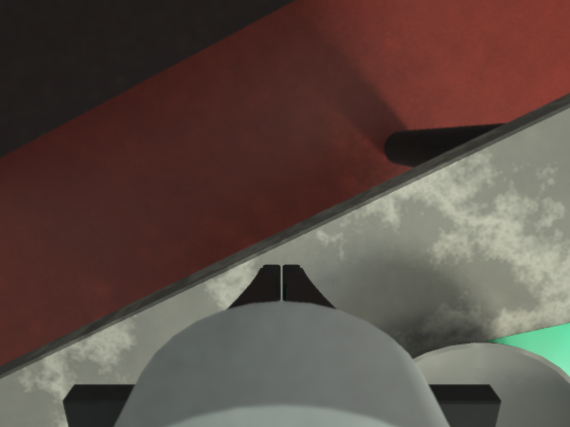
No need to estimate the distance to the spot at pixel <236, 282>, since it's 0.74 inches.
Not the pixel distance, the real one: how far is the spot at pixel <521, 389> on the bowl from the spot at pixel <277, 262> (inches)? 7.2 inches.
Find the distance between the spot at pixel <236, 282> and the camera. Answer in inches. Roughly 9.5 inches. The 0.74 inches figure must have the wrong number or unit.
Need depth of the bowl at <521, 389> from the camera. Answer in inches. 9.7 inches.
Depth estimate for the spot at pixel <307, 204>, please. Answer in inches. 40.2 inches.
